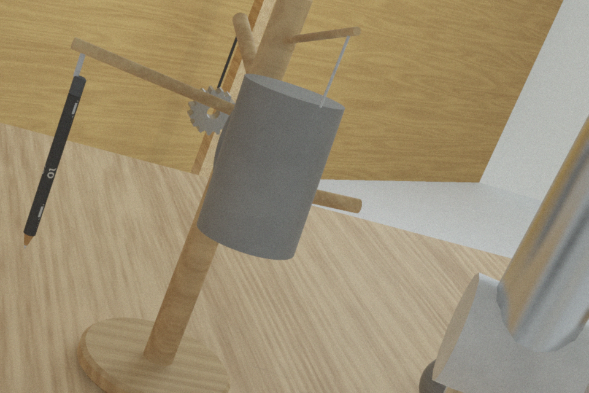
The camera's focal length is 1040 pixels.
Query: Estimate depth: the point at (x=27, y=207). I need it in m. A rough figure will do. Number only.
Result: 0.97
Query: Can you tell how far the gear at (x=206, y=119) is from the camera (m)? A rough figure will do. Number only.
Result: 0.79
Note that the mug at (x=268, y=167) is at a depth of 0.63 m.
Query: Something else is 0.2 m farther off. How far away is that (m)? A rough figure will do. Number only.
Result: 0.83
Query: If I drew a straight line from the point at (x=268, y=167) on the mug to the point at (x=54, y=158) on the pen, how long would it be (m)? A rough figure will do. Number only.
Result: 0.16
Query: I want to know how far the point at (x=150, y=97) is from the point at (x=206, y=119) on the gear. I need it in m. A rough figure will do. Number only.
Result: 3.16
